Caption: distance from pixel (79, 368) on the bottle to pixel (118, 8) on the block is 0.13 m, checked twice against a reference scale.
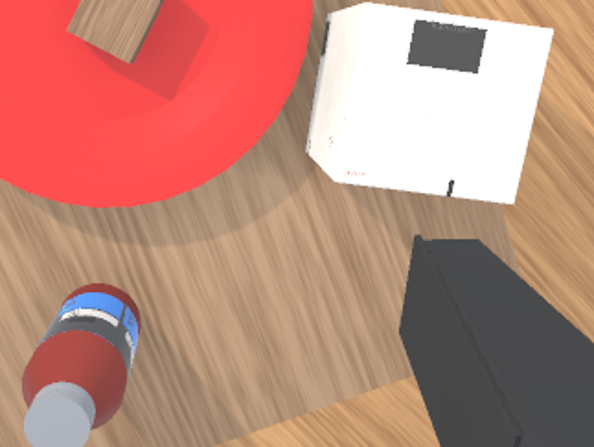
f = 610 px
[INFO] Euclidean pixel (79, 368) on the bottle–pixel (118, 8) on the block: 0.13 m
